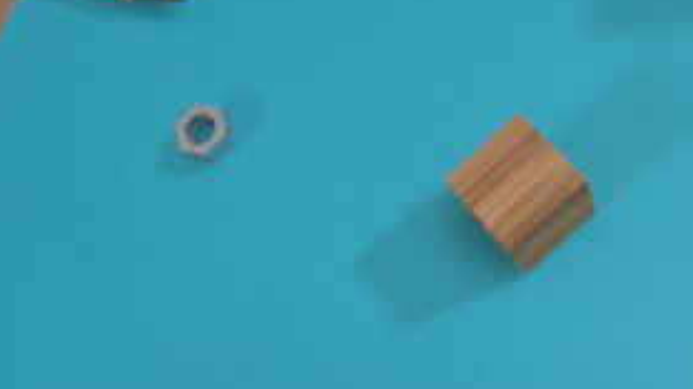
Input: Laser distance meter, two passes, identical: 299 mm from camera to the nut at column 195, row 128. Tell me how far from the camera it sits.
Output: Depth: 299 mm.
